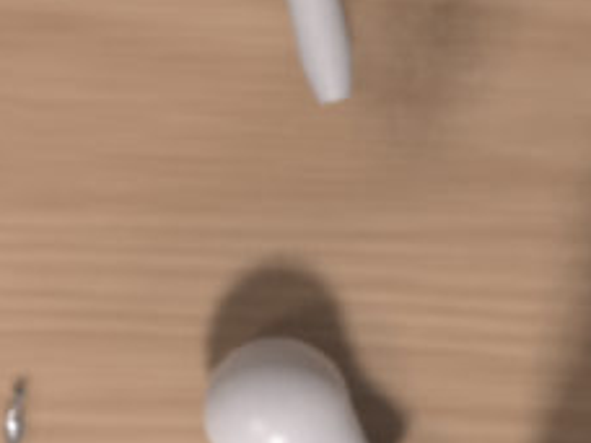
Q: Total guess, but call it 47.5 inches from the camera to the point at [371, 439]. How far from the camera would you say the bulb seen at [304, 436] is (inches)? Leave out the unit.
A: 8.4
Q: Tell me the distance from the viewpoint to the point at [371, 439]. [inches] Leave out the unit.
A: 9.6
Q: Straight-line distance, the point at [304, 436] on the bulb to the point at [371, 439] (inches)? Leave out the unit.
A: 1.3
